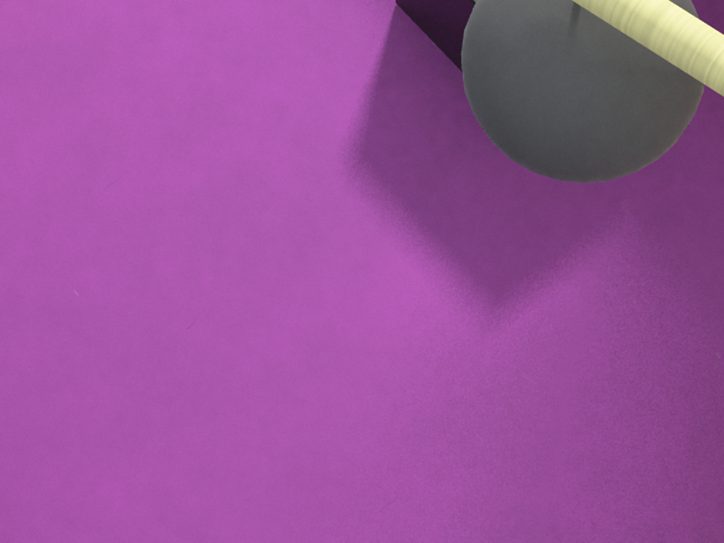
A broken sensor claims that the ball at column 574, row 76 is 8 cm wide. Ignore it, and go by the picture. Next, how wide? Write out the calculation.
Distance ≈ 115.1 cm
Edges: (464, 31), (660, 155)
Size in pixels = sqrt((660 - 464)^2 + (155 - 31)^2) = 232 px
Focal length ≈ 4280 px
Actual size = distance * size in pixels / focal length = 115.1 * 232 / 4280 = 6.2 cm
